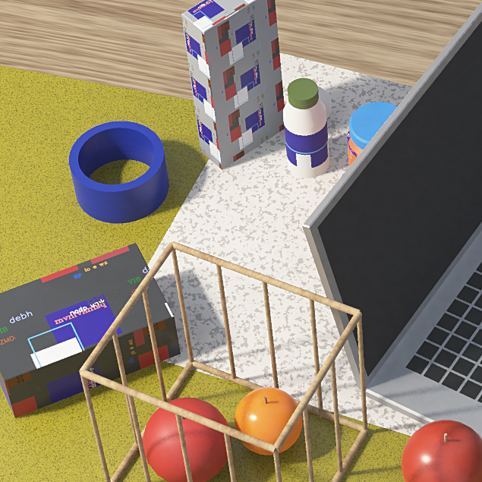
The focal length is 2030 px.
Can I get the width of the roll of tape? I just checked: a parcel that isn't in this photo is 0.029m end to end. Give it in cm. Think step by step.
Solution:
Depth ~ 199.5 cm
Endpoints: (72, 182), (165, 162)
Span in pixels = sqrt((165 - 72)**2 + (182 - 162)**2) = 95 px
True span = depth * span in pixels / focal length = 199.5 * 95 / 2030 = 9.3 cm
